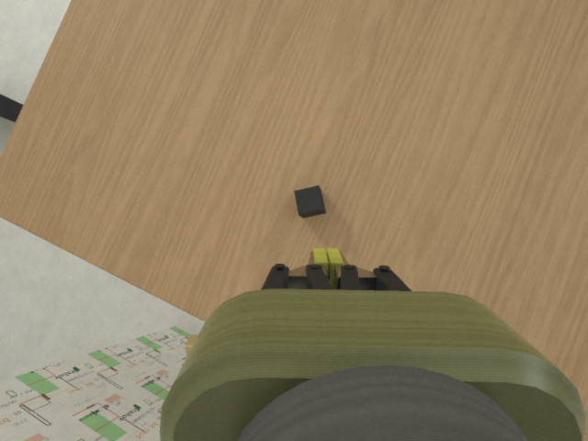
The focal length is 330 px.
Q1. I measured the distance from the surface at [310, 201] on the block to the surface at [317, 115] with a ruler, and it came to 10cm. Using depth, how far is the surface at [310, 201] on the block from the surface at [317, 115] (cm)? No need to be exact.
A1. 10cm

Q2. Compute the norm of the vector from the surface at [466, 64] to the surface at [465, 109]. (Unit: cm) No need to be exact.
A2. Roughly 5cm

